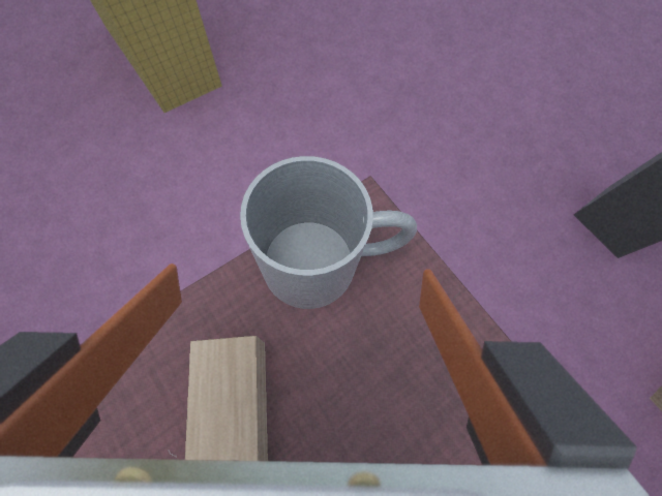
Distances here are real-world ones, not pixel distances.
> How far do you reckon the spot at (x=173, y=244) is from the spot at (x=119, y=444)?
108 centimetres
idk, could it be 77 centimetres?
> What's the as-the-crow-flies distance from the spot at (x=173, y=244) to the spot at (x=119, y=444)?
108 centimetres
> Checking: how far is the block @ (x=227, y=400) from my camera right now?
20 centimetres
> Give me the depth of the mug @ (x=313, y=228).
29 centimetres
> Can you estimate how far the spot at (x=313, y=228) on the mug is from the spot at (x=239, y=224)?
102 centimetres
